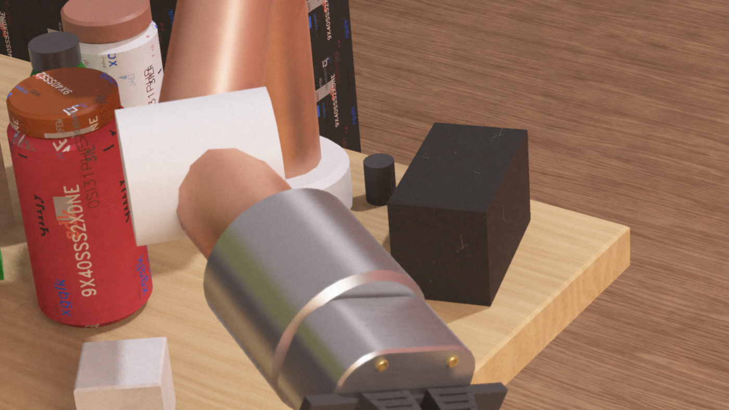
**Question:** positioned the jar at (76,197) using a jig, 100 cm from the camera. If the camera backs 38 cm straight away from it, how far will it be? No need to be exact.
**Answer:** 138 cm

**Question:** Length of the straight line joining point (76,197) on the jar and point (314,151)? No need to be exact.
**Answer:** approximately 16 cm

